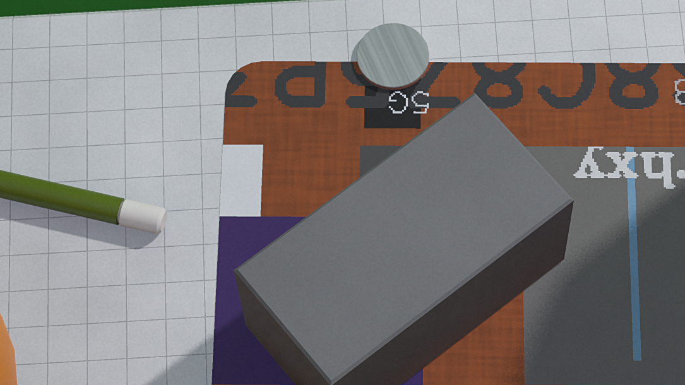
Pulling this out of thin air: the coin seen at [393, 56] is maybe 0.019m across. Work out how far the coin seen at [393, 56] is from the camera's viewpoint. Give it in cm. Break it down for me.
Physical span ≈ 2.3 cm
Endpoints: (357, 56), (428, 56)
Span in pixels = 428 - 357 = 71 px
Focal length ≈ 2120 px
Distance from the camera = focal length * physical span / span in pixels = 2120 * 2.3 / 71 = 68.7 cm
